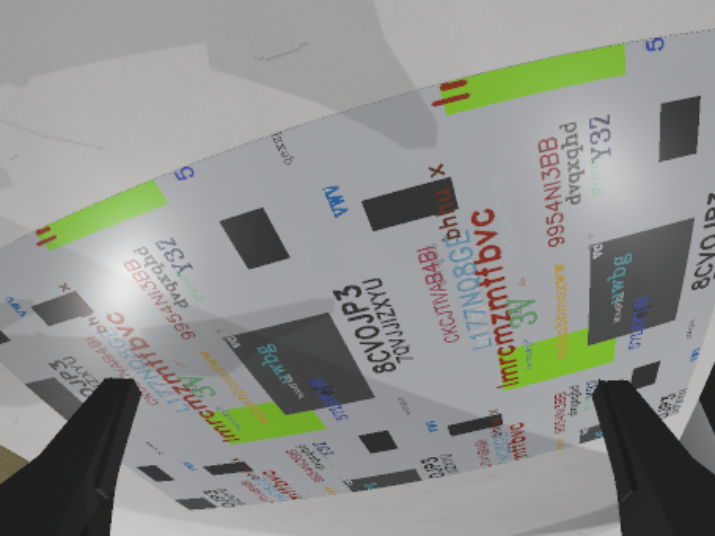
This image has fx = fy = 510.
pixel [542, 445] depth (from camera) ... 24.2 centimeters
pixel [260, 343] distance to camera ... 17.7 centimeters
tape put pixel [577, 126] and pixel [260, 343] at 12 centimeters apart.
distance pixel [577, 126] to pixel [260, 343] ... 12 centimeters
